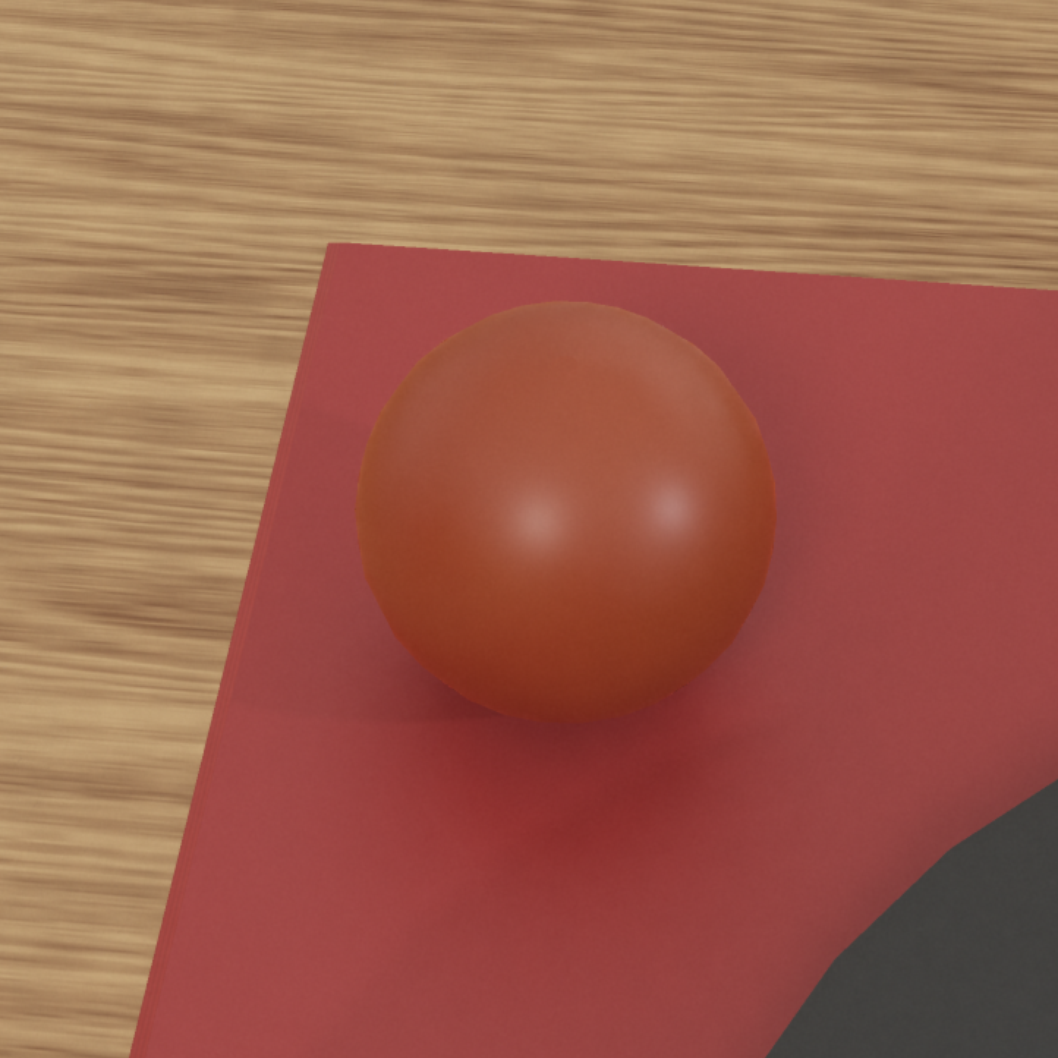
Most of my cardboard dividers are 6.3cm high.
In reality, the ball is 4cm wide.
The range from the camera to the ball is 20cm.
